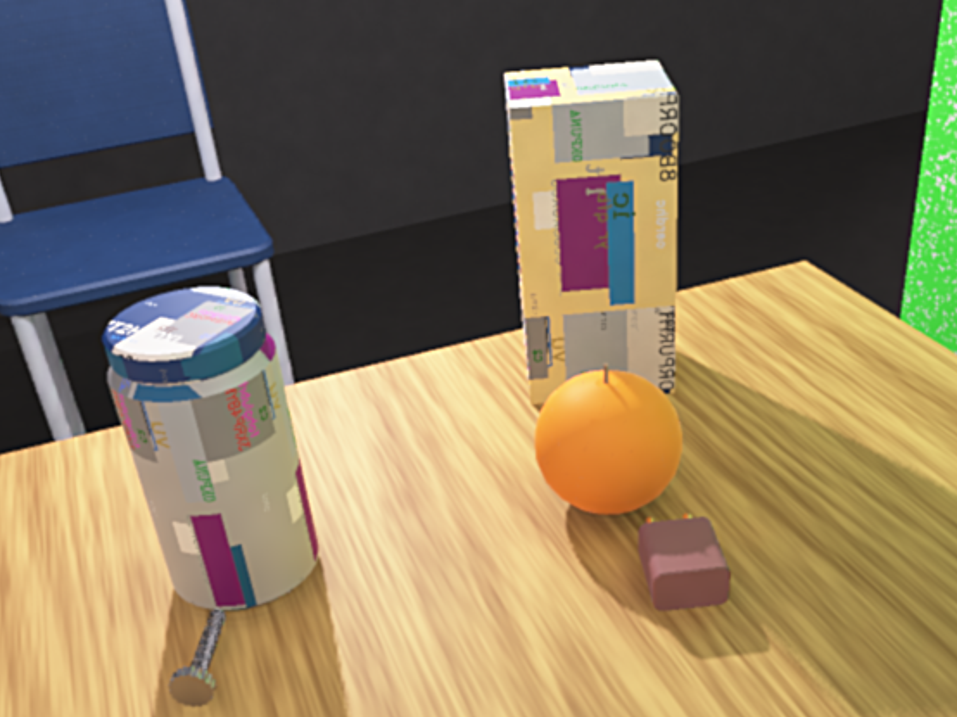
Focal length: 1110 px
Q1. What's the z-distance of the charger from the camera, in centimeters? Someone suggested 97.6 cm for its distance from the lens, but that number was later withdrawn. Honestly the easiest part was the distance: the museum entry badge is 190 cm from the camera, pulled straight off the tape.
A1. 49.9 centimetres

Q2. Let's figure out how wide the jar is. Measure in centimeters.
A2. 6.8 centimetres

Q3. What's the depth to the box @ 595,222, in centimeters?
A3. 60.5 centimetres

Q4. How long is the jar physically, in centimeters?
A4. 15 centimetres

